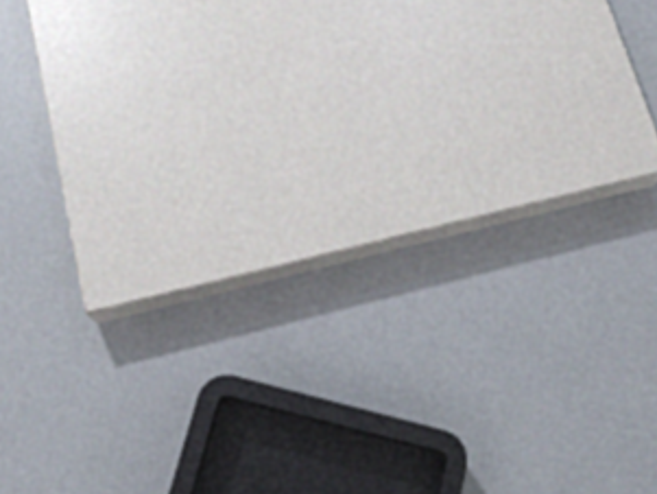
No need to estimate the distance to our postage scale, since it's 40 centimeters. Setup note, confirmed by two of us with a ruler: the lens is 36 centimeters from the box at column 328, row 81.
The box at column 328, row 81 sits 36 centimeters from the camera.
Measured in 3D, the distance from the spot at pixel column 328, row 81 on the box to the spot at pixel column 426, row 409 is 13 centimeters.
